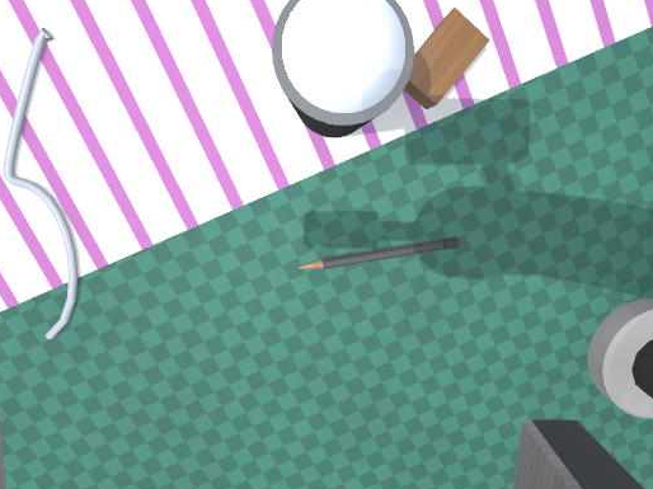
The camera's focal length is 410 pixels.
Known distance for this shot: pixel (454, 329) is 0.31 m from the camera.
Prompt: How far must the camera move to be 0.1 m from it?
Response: 0.21 m

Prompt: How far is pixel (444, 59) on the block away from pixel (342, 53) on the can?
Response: 0.127 m

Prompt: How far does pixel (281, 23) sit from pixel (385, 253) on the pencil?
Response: 0.179 m

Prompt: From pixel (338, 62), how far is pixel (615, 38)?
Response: 0.24 m

